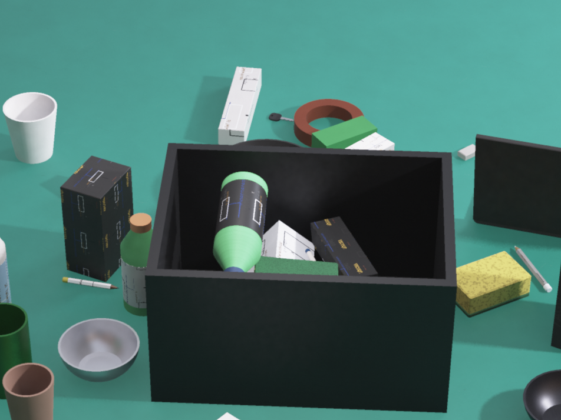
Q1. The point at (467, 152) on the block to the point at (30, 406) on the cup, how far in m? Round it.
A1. 0.9 metres

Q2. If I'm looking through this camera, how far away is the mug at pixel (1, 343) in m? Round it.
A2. 2.4 metres

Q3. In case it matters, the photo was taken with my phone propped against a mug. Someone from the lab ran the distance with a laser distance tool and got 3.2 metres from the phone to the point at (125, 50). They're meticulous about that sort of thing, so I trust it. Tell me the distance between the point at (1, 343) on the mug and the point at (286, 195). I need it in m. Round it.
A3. 0.5 metres

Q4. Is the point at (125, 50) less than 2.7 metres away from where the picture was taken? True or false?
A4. false

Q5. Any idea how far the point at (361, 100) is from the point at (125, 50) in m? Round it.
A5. 0.4 metres

